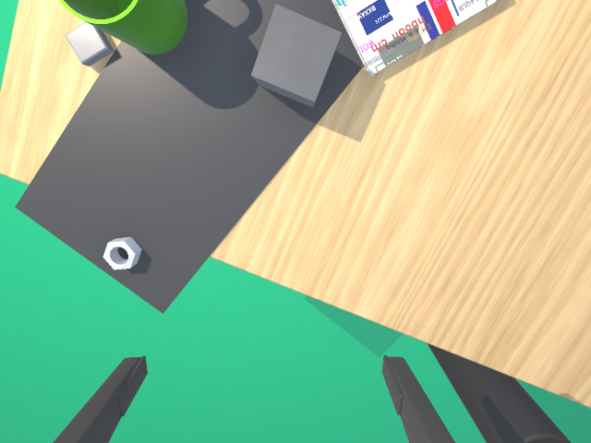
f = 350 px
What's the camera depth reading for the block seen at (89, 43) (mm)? 344
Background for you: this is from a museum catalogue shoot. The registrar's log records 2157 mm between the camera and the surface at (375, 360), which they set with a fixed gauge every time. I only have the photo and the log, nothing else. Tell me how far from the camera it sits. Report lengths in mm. 2157
